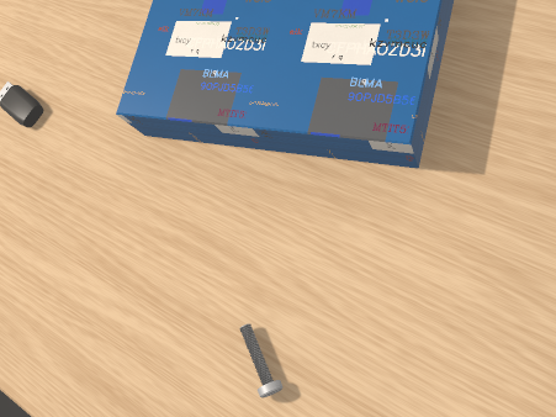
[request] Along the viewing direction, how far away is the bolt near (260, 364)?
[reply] 26 centimetres.
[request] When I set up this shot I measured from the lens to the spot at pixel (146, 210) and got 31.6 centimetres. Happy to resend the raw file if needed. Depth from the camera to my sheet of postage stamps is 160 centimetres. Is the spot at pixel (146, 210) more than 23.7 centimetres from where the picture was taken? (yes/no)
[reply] Yes.
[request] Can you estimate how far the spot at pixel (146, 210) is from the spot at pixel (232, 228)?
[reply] 5.6 centimetres.
